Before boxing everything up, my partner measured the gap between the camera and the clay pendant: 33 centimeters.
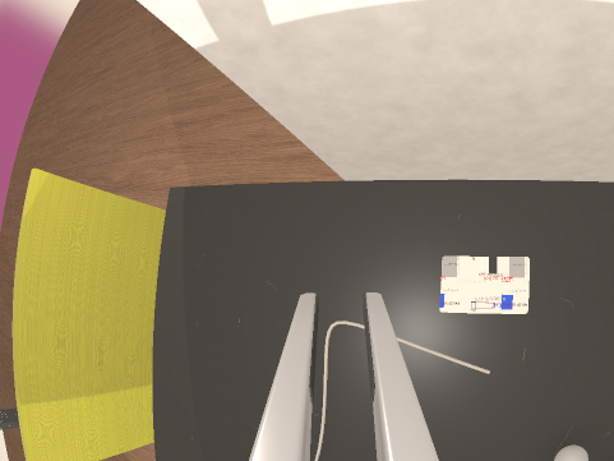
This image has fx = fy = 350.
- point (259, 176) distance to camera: 149 centimeters
